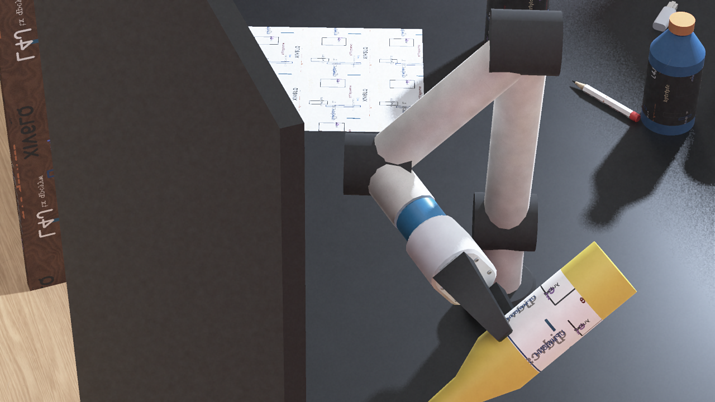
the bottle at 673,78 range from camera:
2.34 metres
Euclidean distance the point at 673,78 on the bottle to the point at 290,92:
0.47 metres
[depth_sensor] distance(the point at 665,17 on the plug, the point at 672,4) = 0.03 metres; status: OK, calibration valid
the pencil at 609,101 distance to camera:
2.31 metres
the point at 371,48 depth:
2.39 metres
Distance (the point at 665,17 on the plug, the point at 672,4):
0.03 metres
